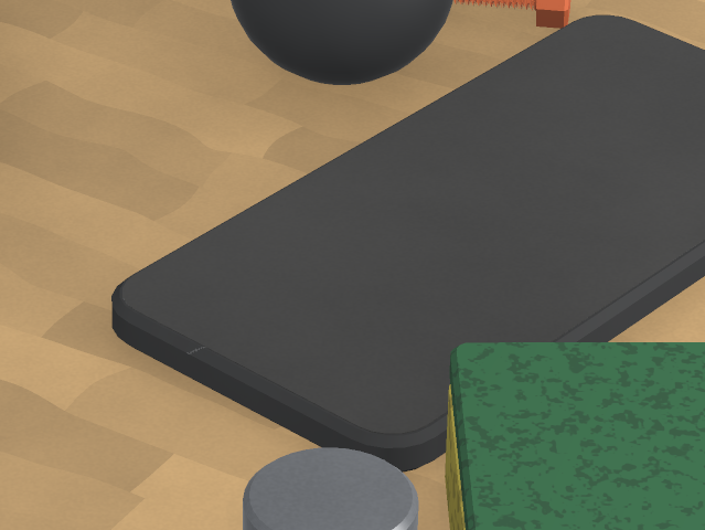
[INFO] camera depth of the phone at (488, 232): 0.668 m
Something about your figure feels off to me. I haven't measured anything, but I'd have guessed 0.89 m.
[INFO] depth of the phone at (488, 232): 0.668 m
